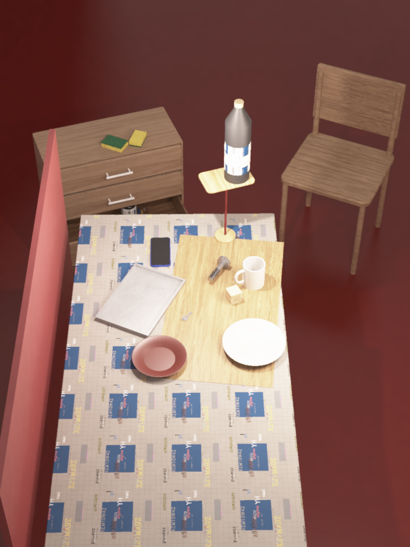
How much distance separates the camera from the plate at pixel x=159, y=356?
3.25 meters.
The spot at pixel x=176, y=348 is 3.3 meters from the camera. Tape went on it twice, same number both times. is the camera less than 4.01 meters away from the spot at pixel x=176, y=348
Yes.
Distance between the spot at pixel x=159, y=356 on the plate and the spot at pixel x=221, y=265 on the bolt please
0.45 meters.
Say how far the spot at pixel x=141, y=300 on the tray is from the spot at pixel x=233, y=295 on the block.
0.32 meters.
